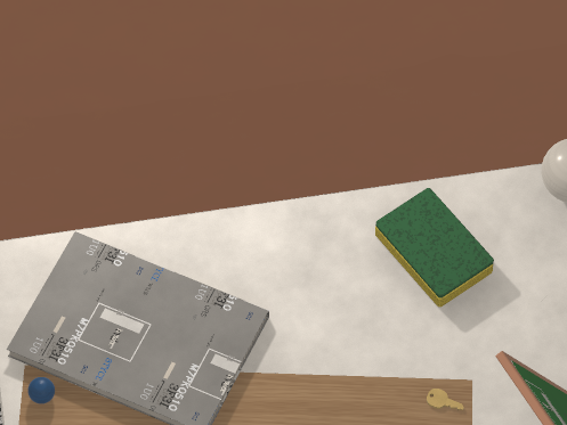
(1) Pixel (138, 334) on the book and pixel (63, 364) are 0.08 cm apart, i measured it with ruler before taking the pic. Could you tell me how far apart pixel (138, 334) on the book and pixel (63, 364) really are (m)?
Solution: It looks closer to 0.08 m, so I'd double-check that 0.08 cm.
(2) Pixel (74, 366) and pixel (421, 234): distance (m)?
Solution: Just about 0.37 m.
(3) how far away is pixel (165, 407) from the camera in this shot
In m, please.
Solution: Looks like 2.58 m.
